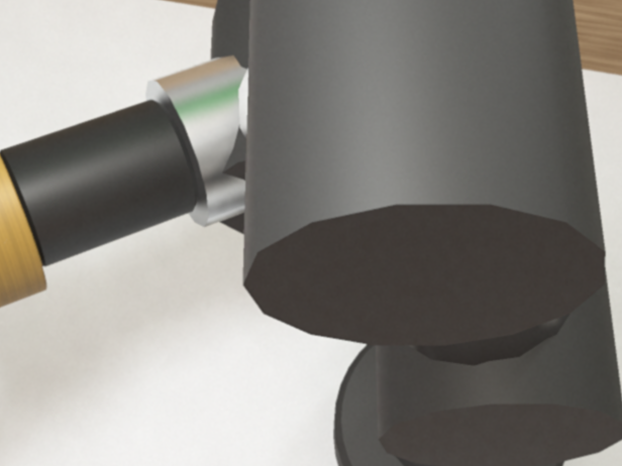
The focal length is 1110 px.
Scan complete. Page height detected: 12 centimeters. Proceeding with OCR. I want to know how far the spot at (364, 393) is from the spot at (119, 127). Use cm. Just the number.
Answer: 20.7
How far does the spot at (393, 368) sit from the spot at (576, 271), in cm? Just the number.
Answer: 14.9
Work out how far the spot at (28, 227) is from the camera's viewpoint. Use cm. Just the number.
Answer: 47.2
